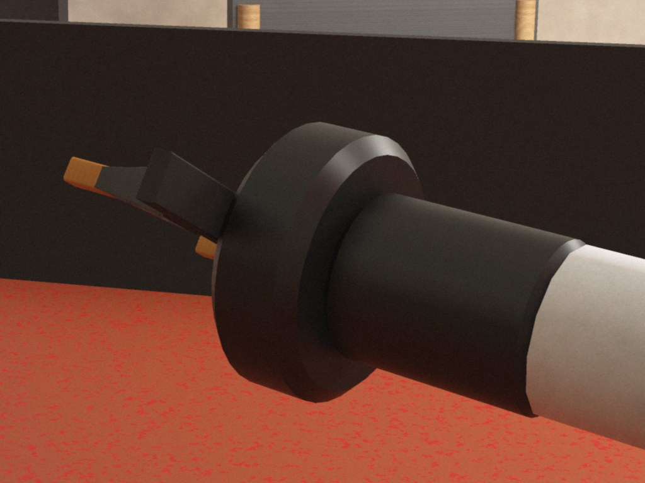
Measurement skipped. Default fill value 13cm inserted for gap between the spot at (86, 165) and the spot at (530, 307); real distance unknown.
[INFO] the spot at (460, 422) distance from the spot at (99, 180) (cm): 44.6
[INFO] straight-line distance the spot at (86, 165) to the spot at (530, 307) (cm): 13.4
